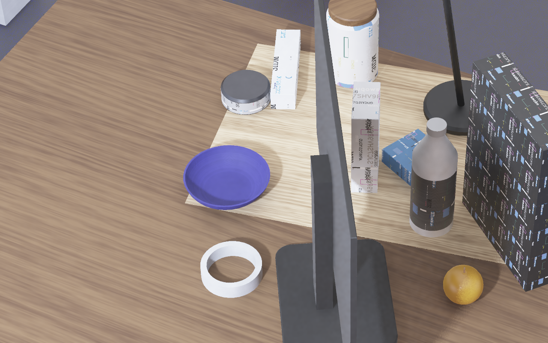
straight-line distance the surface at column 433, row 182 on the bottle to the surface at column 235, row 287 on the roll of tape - 0.3 m
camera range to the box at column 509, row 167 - 2.3 m
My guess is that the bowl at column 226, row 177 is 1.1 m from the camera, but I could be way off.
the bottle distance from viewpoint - 2.3 m
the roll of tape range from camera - 2.3 m
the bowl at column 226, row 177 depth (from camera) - 2.5 m
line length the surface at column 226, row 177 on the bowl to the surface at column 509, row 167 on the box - 0.5 m
